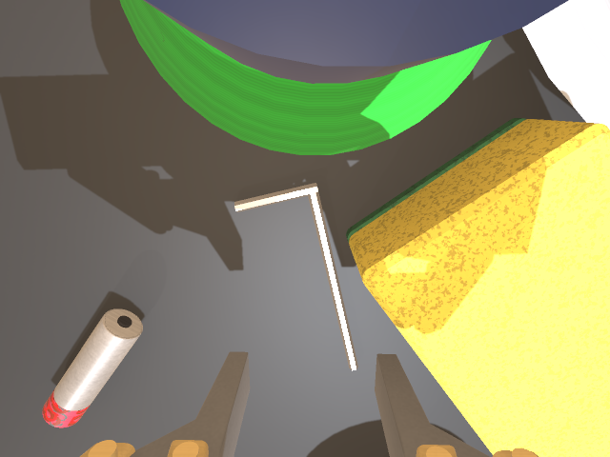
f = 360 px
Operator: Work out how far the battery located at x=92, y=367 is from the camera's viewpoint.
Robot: About 125 mm.
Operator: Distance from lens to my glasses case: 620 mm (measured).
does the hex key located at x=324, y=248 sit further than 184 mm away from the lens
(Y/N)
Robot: N.
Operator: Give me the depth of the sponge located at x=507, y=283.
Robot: About 93 mm.
